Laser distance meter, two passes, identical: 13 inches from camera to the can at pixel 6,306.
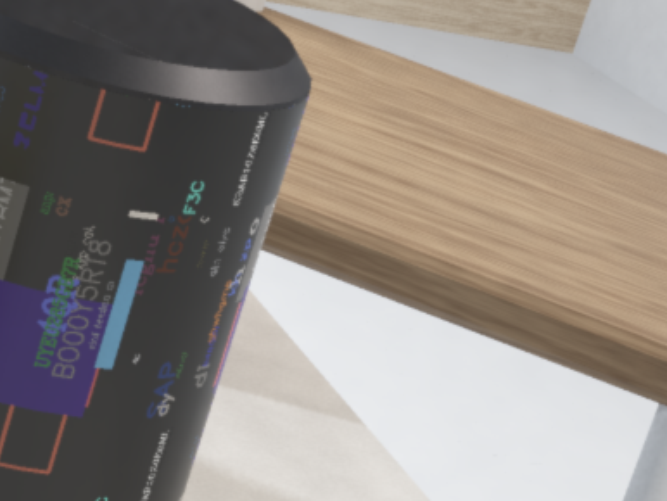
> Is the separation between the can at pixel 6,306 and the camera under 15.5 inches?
yes
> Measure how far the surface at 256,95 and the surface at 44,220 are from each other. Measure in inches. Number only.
1.2
